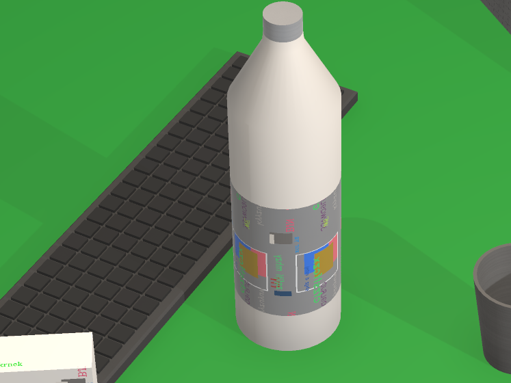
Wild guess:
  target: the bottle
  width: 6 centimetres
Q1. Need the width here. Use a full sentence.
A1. Width-wise, the bottle comes in at 9 centimetres.

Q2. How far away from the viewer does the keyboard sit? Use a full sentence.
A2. Along the camera's viewing axis, the keyboard is 192 centimetres out.

